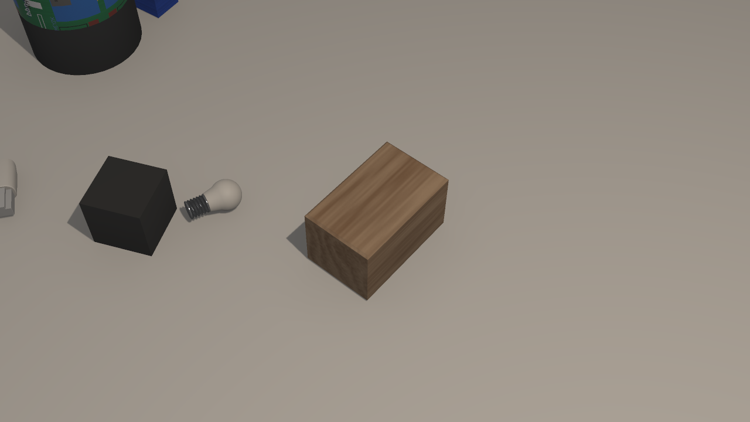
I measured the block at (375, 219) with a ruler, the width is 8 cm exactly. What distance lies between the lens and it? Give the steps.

Actual size = 8.0 cm (as stated)
Endpoints: (324, 269), (426, 166)
Size in the image = sqrt((426 - 324)^2 + (269 - 166)^2) = 145 px
Focal length ≈ 900 px
Distance = focal length * actual size / size in the image = 900 * 8.0 / 145 = 49.7 cm
